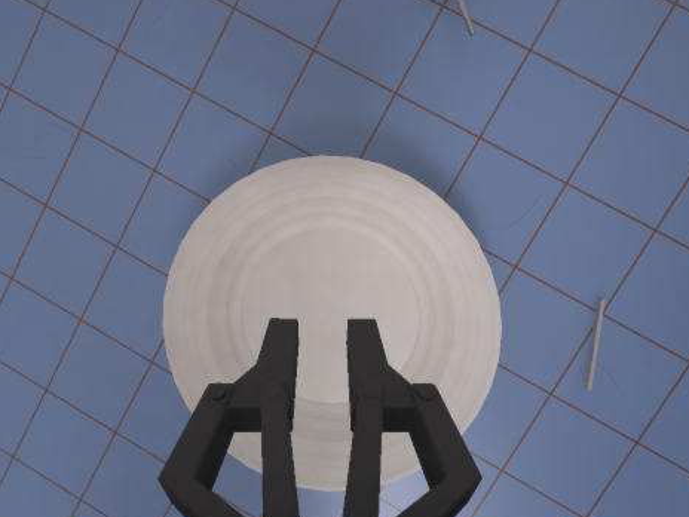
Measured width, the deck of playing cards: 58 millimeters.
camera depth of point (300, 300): 233 millimeters.
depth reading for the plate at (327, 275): 230 millimeters.
